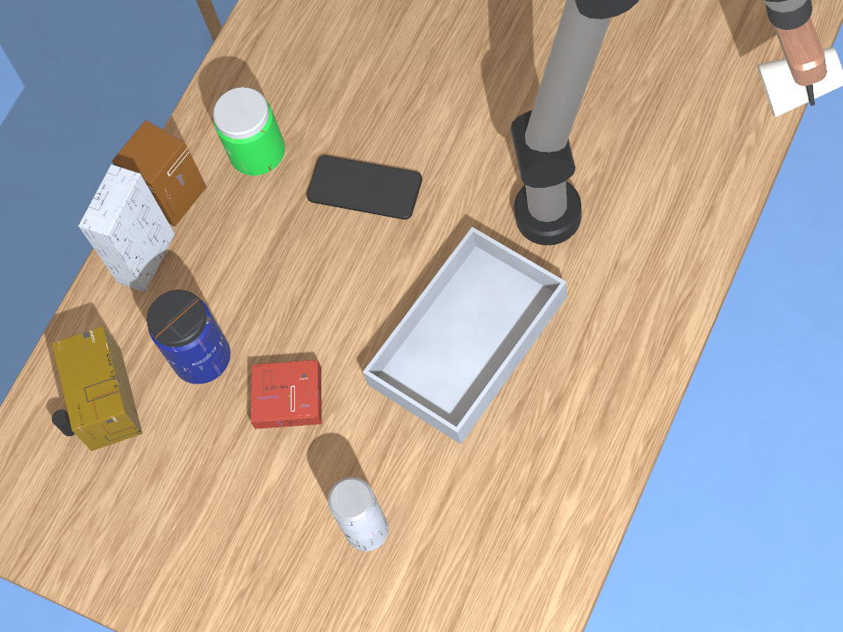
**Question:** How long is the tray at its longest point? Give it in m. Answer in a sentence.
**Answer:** It's 0.24m long.

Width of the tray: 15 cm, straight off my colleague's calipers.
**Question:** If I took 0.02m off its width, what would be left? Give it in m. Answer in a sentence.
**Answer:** It works out to 0.13m.

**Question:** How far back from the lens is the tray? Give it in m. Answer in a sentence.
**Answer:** The depth is 1.95m.

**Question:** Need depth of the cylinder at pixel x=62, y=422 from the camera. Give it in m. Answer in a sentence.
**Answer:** The depth is 1.92m.

